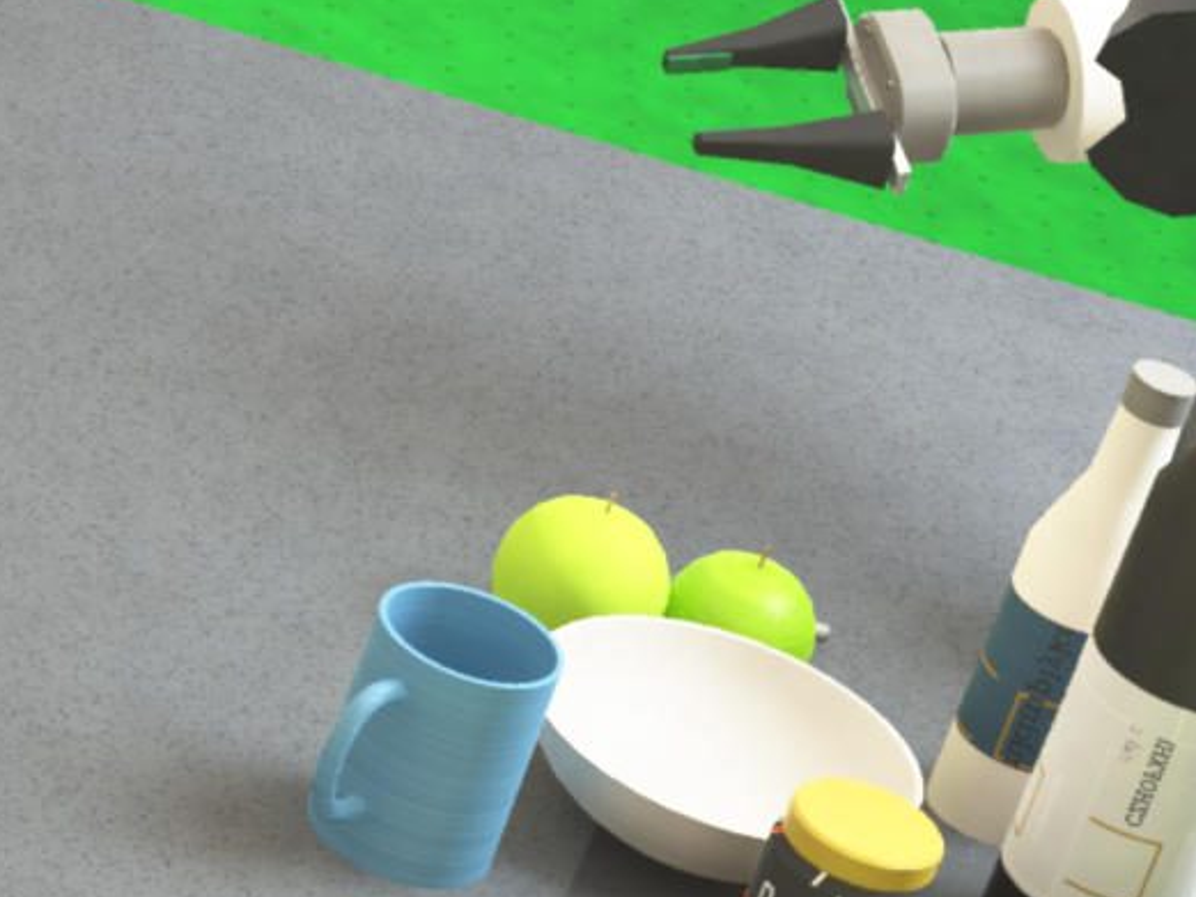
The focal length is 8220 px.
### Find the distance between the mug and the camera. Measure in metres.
3.45 metres.

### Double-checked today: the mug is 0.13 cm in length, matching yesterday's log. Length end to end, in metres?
About 0.13 metres, going by the photo. Is 0.13 cm a typo?

